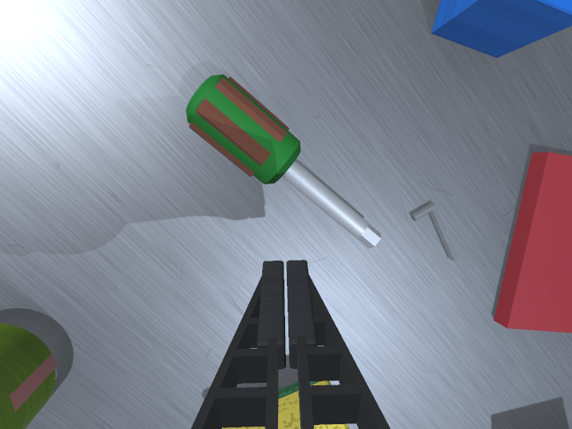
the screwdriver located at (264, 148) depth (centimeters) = 13.2
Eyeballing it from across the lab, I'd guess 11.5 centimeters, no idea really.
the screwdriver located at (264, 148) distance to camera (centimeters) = 13.2
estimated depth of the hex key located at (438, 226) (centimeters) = 17.5
